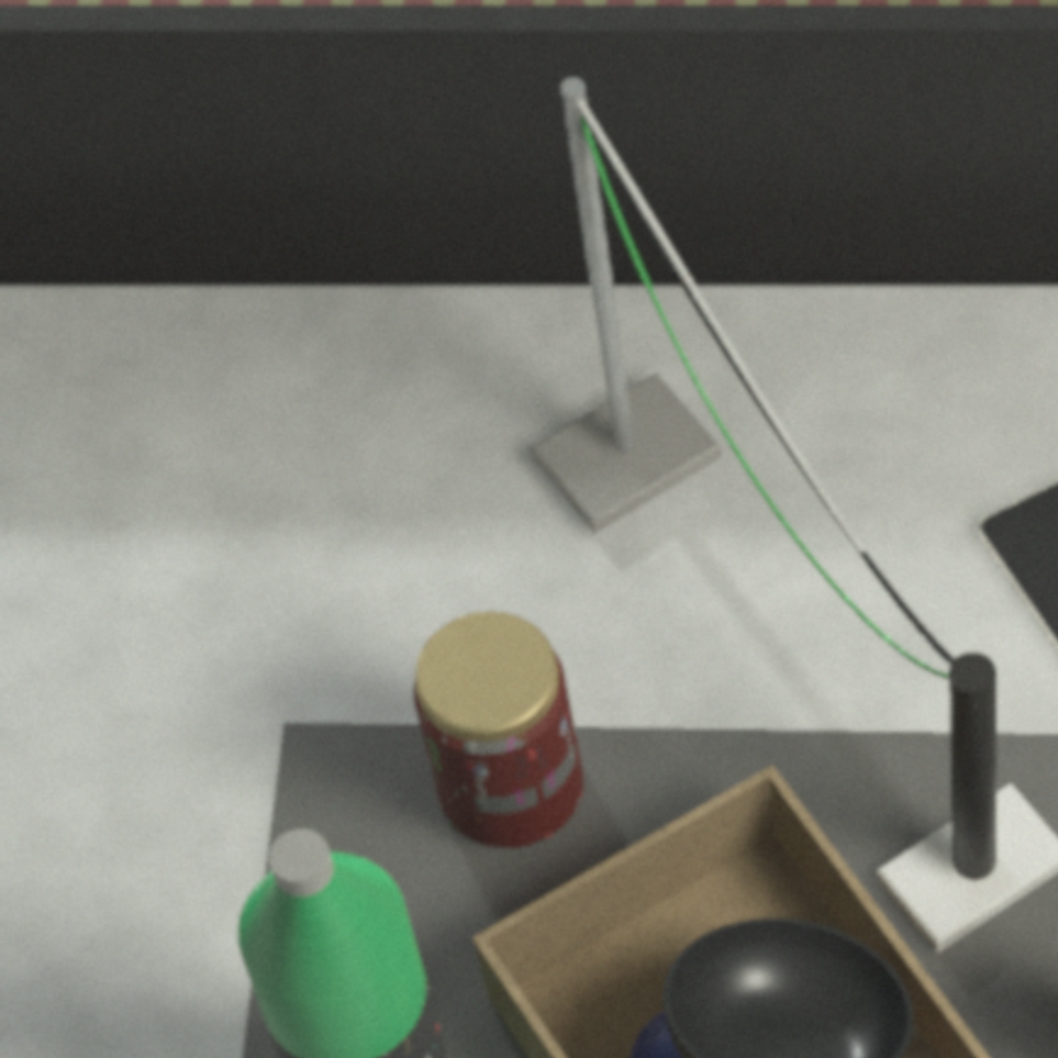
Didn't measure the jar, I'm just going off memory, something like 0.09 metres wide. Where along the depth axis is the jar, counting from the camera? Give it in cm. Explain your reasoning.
Actual size ~ 8.4 cm
Edges: (424, 744), (570, 715)
Size in the image = sqrt((570 - 424)**2 + (744 - 715)**2) = 149 px
Focal length ~ 3920 px
Distance = focal length * actual size / size in the image = 3920 * 8.4 / 149 = 221.0 cm
